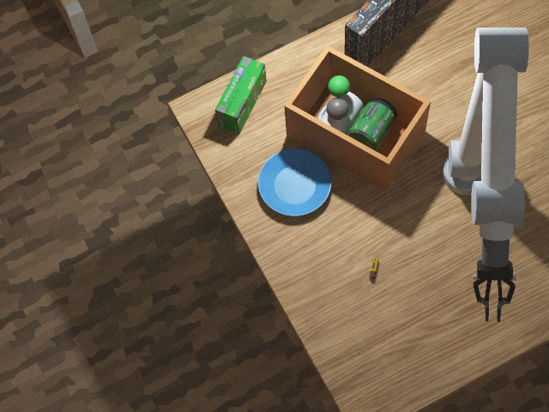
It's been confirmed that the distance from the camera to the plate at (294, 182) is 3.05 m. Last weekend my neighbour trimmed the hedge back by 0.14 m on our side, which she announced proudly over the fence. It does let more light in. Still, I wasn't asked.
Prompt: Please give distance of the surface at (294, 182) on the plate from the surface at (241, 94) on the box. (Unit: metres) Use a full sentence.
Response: Measured in 3D, the distance from the surface at (294, 182) on the plate to the surface at (241, 94) on the box is 0.26 m.

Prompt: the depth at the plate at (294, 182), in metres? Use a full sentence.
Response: The plate at (294, 182) sits 3.05 m from the camera.

